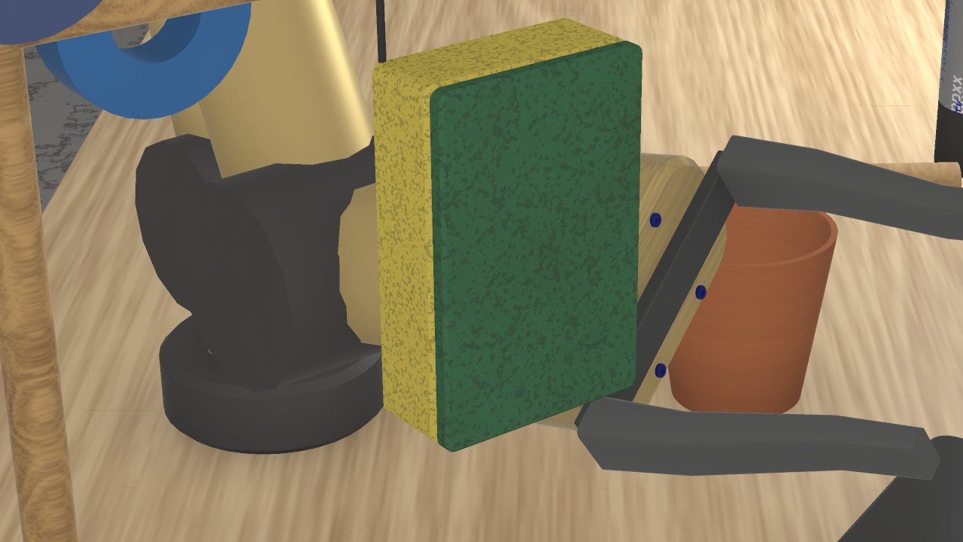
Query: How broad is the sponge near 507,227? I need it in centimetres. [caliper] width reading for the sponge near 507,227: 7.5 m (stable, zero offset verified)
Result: I think there's been a mix-up: it looks like 7.5 cm, not 7.5 m.
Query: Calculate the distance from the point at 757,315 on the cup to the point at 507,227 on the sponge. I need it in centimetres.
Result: 40.7 cm
